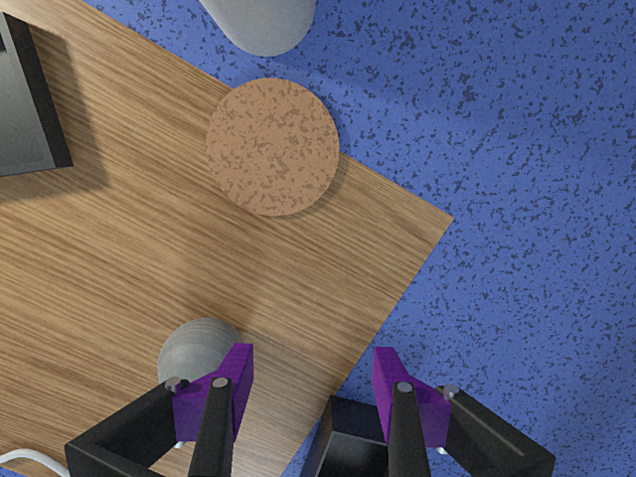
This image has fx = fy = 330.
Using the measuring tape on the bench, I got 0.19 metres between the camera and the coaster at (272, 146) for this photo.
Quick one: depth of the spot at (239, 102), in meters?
0.18
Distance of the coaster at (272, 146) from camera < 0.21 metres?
Yes.
